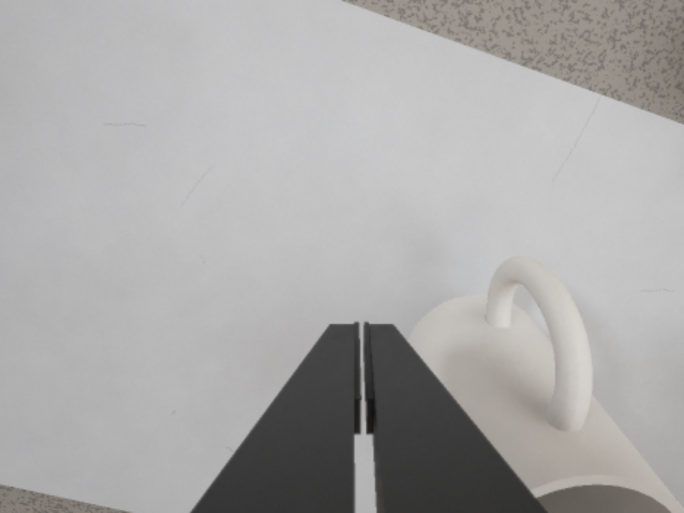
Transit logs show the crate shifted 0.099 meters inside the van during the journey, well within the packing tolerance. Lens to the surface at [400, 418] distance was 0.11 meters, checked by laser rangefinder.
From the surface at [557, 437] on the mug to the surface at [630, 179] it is 0.16 meters.
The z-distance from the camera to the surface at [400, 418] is 0.11 meters.
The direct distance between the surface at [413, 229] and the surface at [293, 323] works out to 0.09 meters.
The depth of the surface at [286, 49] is 0.25 meters.
